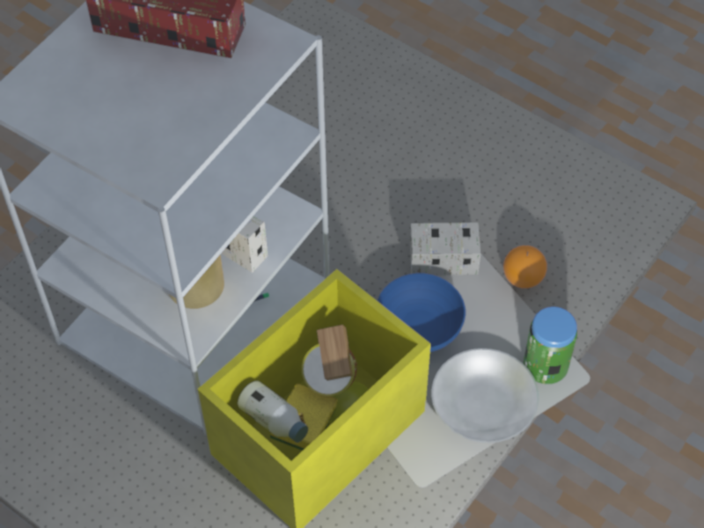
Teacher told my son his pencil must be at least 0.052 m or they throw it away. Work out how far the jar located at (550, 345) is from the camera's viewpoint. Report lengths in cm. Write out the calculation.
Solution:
True size ≈ 7.5 cm
Edge pixels: (527, 340), (572, 349)
Size in the image = √((572 - 527)² + (349 - 340)²) = 46 px
Focal length ≈ 1360 px
Distance = focal length · true size / size in the image = 1360 · 7.5 / 46 = 221.7 cm
